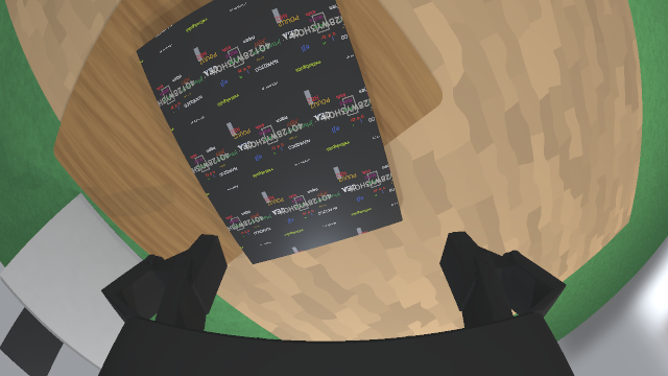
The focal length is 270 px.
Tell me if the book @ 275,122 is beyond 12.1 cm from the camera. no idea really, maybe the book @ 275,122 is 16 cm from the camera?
Yes.

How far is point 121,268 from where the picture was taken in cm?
107.4

